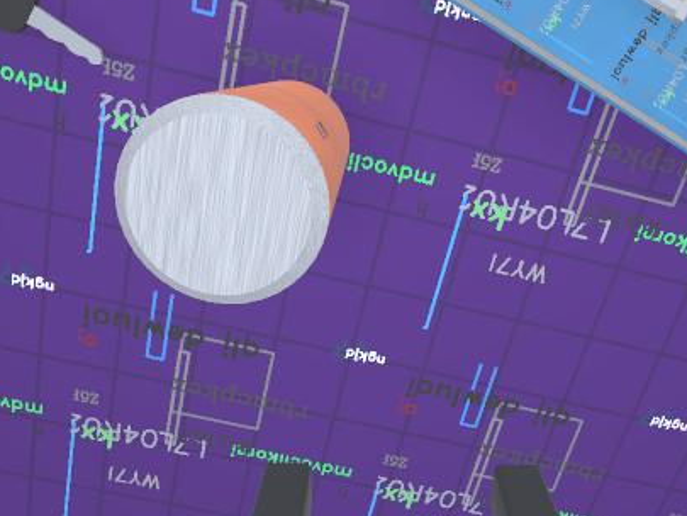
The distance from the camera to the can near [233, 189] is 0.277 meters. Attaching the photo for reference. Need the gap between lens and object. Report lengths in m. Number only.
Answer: 0.277
